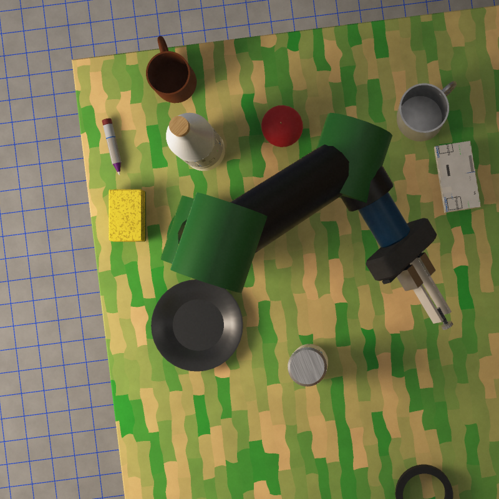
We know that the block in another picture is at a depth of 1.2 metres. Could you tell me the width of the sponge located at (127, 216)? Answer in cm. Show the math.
Depth ~ 196.8 cm
Edges: (108, 215), (145, 215)
Size in pixels = 145 - 108 = 37 px
Focal length ~ 1120 px
Actual size = depth * size in pixels / focal length = 196.8 * 37 / 1120 = 6.5 cm
